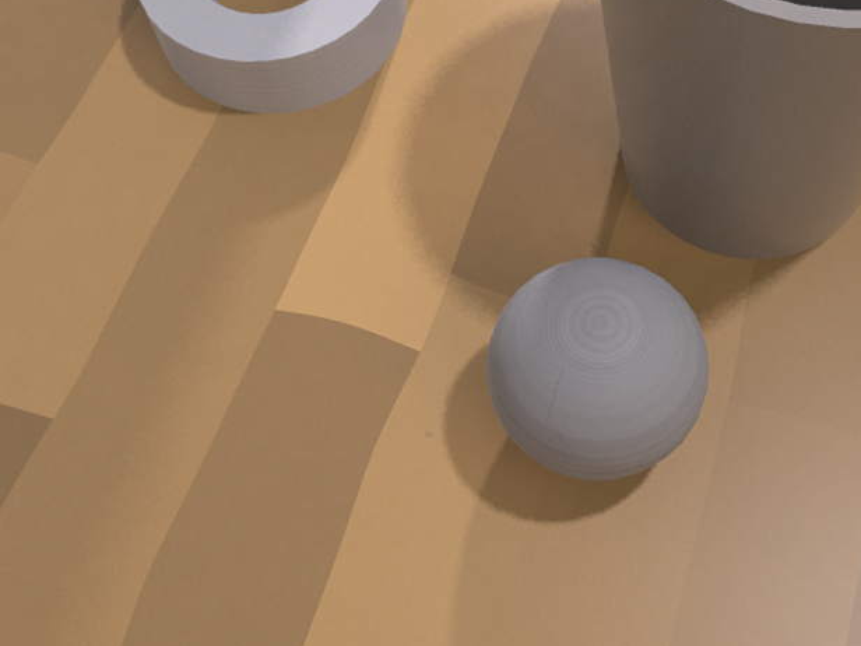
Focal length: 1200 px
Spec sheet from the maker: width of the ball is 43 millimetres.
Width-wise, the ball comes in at 43 millimetres.
